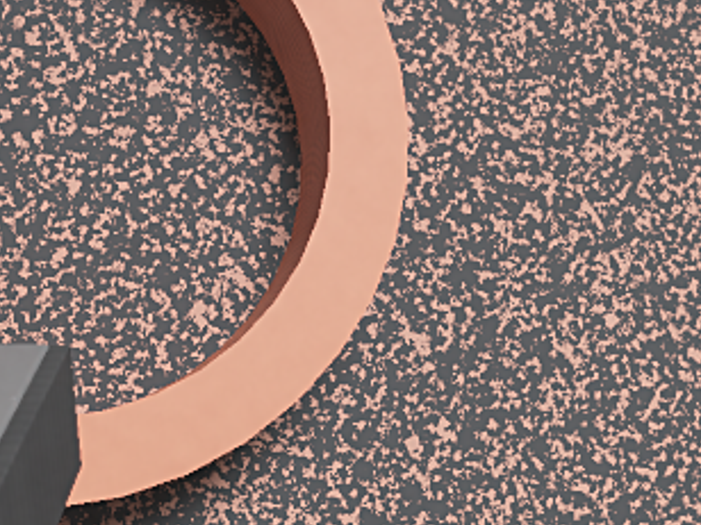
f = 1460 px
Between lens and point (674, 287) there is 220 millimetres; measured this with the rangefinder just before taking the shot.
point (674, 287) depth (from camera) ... 220 millimetres.
